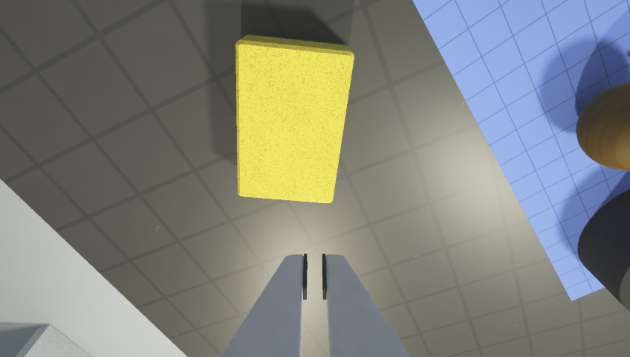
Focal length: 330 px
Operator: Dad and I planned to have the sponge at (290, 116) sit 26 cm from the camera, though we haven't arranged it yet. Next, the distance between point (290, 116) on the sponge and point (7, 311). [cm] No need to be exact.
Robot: 225 cm
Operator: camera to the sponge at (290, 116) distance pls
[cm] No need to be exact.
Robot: 21 cm
